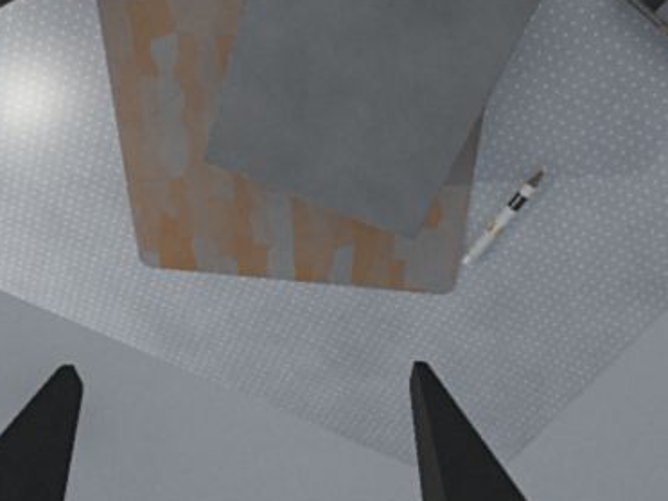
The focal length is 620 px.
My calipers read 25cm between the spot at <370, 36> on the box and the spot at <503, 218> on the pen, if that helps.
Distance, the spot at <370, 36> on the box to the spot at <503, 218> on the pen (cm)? 25cm
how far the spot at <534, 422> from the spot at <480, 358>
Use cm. Roughly 12.1cm
